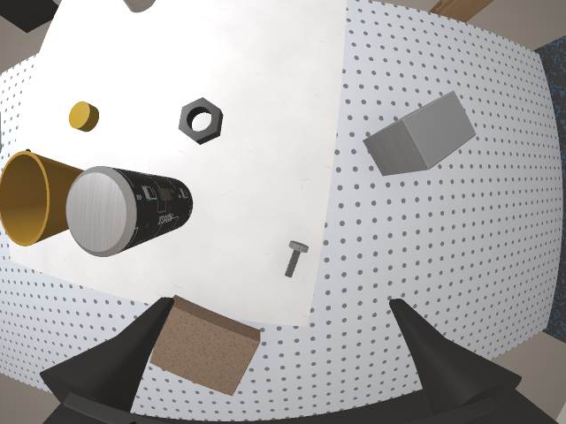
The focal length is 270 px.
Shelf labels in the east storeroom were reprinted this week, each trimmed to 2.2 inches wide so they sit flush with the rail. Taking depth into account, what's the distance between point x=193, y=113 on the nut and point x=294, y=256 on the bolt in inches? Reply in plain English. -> Straight line: 6.8 inches.
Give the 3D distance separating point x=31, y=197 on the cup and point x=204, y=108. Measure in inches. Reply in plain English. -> Looks like 8 inches.
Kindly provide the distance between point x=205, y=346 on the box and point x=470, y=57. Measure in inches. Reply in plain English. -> Somewhere around 19.4 inches.
